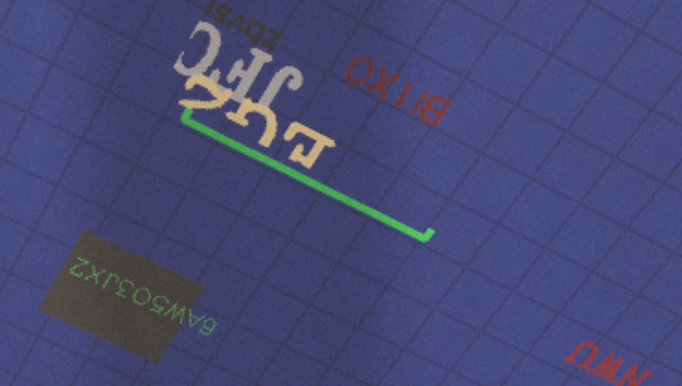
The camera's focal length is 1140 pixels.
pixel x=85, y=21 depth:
0.362 meters.
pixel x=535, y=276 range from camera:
0.421 meters.
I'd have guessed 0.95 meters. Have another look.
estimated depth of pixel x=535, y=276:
0.421 meters.
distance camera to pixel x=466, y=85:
0.384 meters.
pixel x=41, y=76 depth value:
0.37 meters.
